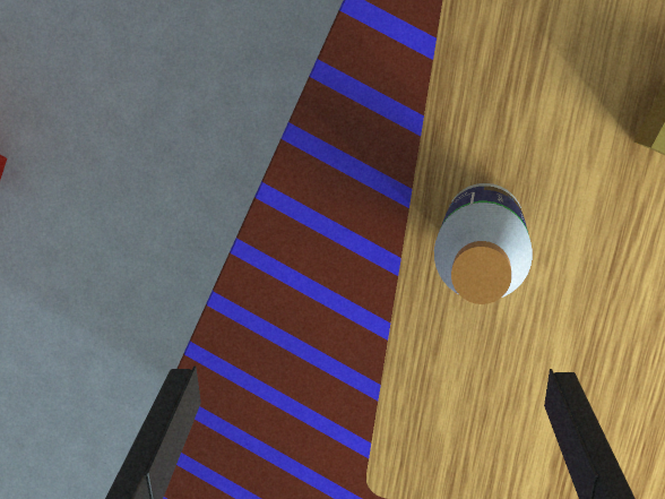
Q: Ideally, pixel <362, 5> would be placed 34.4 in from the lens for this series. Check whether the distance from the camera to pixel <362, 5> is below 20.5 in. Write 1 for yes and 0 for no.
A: 1
